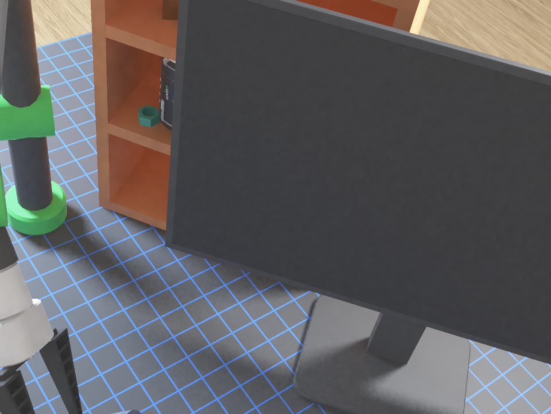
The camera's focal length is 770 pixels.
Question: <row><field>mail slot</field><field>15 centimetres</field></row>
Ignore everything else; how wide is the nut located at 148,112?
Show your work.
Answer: Distance ≈ 99.5 cm
Opposite edges: (138, 116), (159, 116)
Size in the image = 159 − 138 = 21 px
Real size = distance × size in the image / focal length = 99.5 × 21 / 770 = 2.7 cm
